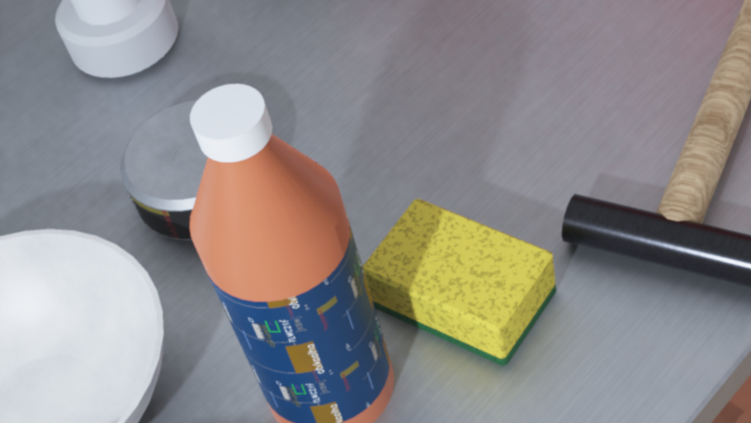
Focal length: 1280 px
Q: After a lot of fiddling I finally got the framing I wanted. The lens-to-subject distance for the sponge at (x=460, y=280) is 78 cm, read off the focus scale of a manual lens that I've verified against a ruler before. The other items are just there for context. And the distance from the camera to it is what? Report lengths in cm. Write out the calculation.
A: Distance ≈ 78.0 cm (given)
Answer: 78.0 cm
